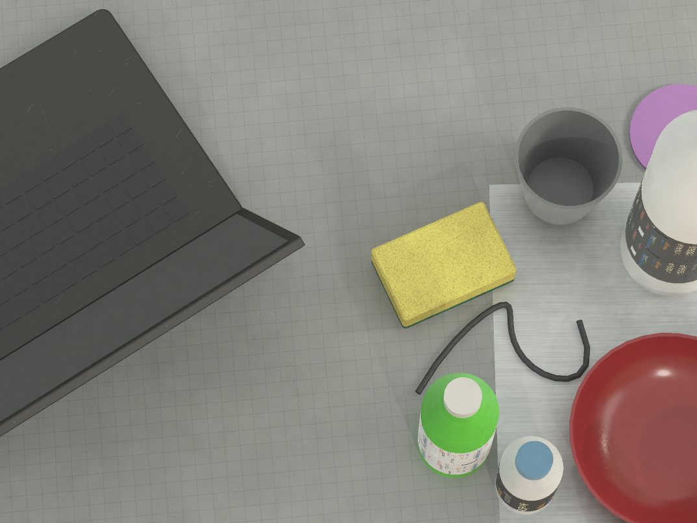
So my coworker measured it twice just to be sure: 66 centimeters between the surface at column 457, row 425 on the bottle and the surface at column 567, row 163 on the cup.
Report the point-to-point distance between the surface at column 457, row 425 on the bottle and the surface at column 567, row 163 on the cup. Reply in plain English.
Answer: I get 66 centimeters.
